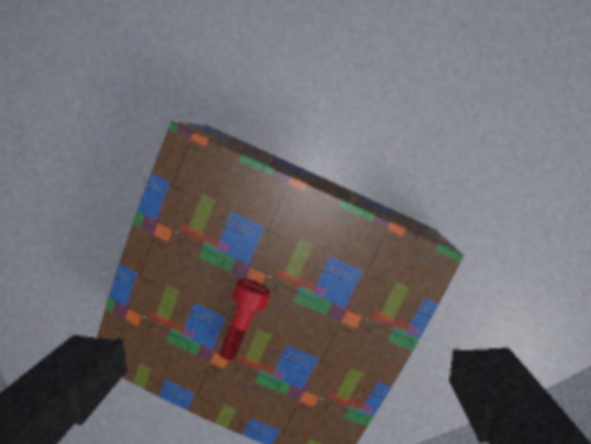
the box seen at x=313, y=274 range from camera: 24.9 cm
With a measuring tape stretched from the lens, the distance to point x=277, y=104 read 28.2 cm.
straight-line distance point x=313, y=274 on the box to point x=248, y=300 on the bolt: 3.5 cm
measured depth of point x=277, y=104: 28.2 cm
